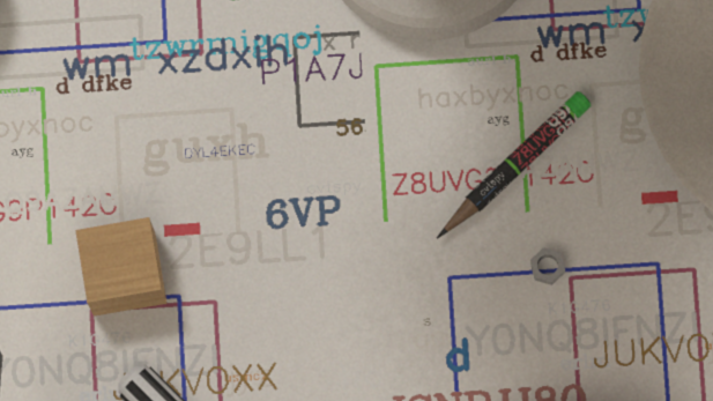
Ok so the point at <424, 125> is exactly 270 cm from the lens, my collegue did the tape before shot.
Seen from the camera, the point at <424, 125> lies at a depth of 270 cm.
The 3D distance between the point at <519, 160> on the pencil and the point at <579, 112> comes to 4 cm.
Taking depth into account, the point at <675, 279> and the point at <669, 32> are 13 cm apart.
